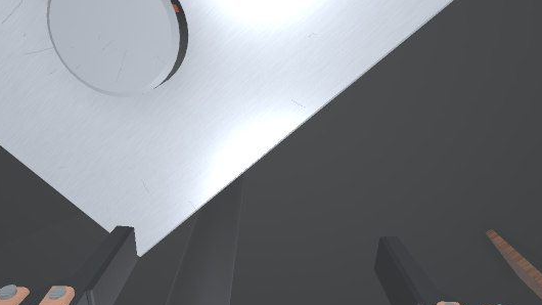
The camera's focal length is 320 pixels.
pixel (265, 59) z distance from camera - 0.241 m
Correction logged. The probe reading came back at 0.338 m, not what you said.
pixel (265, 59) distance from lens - 0.338 m
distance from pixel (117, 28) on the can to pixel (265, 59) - 0.144 m
